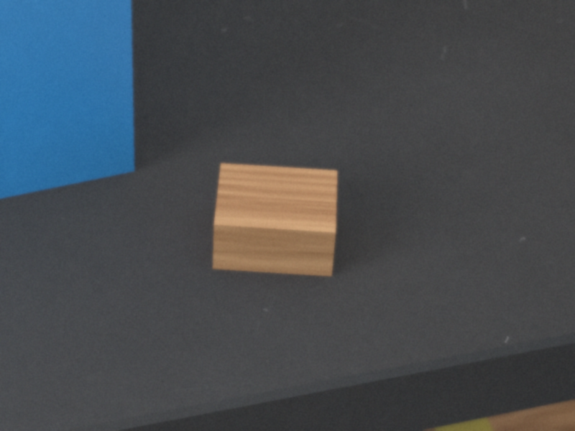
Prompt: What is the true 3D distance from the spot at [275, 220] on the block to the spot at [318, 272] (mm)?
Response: 22 mm

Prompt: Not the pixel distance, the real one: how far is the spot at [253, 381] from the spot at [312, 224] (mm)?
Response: 52 mm

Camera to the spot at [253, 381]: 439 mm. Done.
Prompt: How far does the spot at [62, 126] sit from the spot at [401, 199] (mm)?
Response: 107 mm

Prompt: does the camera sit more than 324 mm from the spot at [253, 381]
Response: yes

